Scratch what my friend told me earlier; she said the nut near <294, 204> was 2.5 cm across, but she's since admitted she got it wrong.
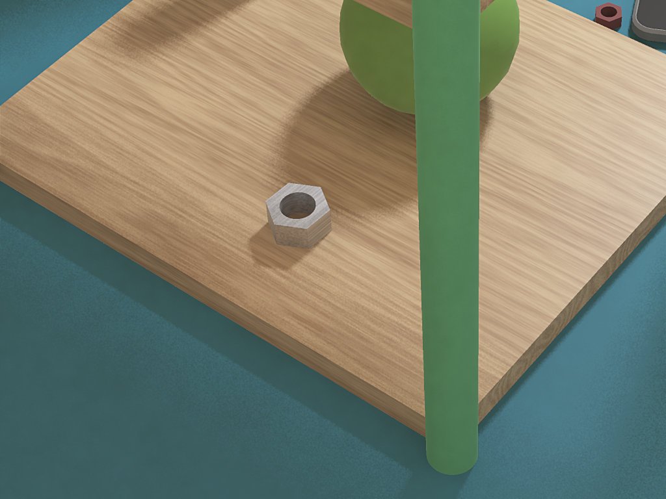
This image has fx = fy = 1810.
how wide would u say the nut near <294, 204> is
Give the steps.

Distance ≈ 79.8 cm
Opposite edges: (270, 226), (327, 205)
Size in the image = √((327 − 270)² + (226 − 205)²) = 61 px
True size = distance × size in the image / focal length = 79.8 × 61 / 1810 = 2.7 cm
